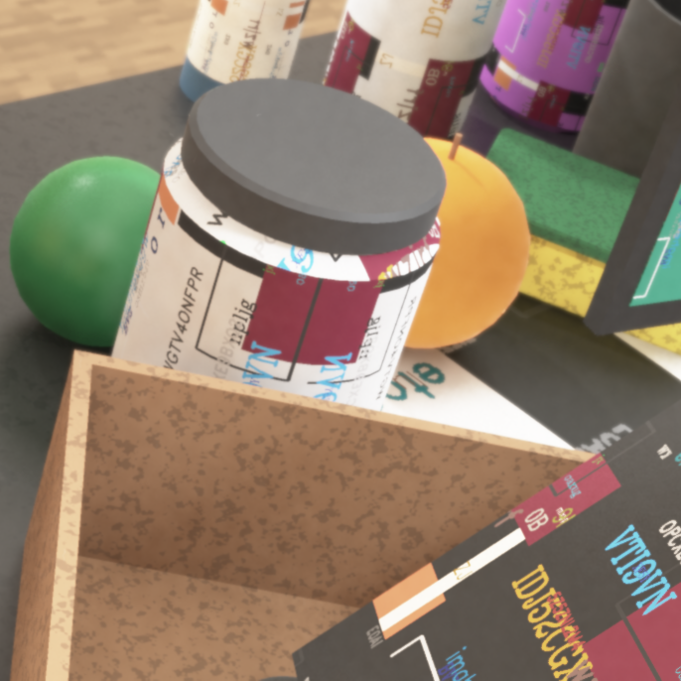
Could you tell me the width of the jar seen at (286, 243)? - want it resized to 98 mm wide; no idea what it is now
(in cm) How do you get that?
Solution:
Distance ≈ 67.9 cm
Edges: (152, 203), (426, 277)
Apparent size = √((426 - 152)² + (277 - 203)²) = 284 px
Focal length ≈ 2230 px
True size = distance · apparent size / focal length = 67.9 · 284 / 2230 = 8.6 cm
